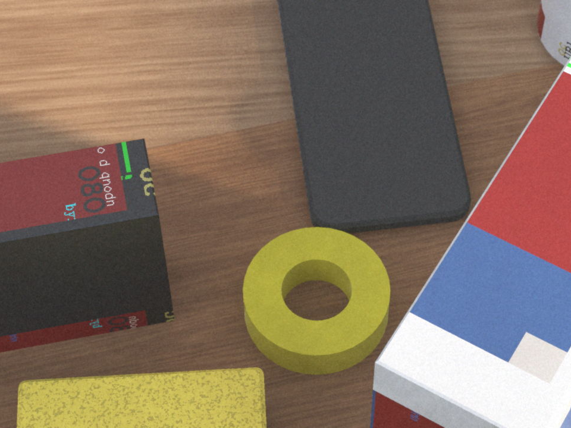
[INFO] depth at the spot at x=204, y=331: 732 millimetres
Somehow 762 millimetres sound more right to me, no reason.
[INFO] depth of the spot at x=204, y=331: 732 millimetres
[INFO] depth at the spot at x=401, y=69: 802 millimetres
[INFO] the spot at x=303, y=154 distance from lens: 775 millimetres
